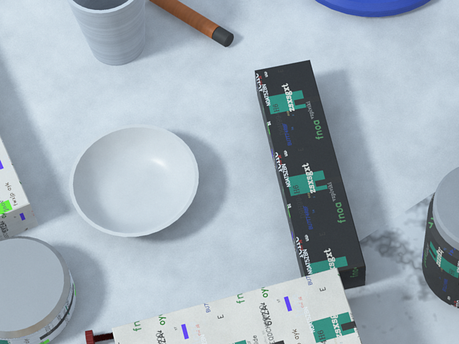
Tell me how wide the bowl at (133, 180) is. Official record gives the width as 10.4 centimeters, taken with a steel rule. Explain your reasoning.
Actual size = 10.4 cm (as stated)
No estimate is needed, so the answer is 10.4 cm.
